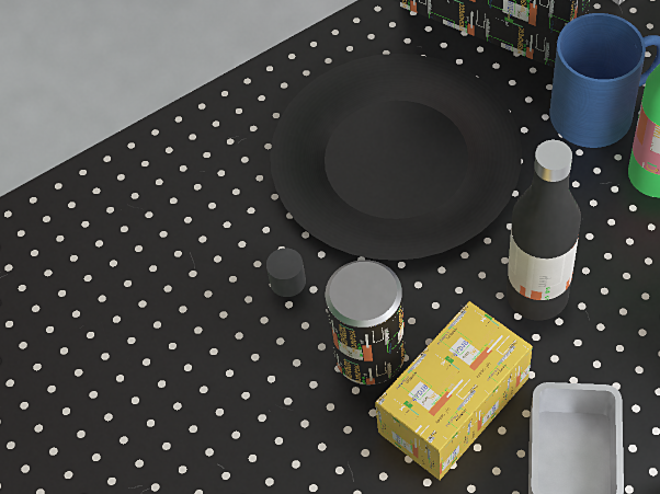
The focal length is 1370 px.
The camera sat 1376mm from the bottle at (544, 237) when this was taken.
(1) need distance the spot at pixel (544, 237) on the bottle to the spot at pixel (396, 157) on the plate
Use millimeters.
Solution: 312mm.
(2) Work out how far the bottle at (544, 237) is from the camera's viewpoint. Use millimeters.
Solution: 1376mm.
